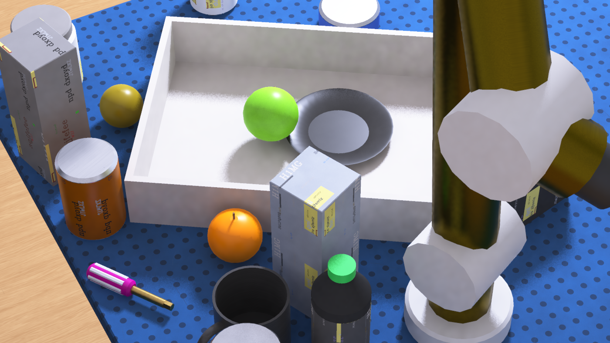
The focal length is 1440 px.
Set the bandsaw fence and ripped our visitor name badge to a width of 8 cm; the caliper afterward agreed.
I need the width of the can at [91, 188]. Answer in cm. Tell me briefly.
The span of the can at [91, 188] from edge to edge is 7 cm.

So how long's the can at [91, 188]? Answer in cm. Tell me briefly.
The span of the can at [91, 188] along its longest direction is 13 cm.

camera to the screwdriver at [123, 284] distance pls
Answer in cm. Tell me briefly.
The camera is separated from the screwdriver at [123, 284] by 167 cm.

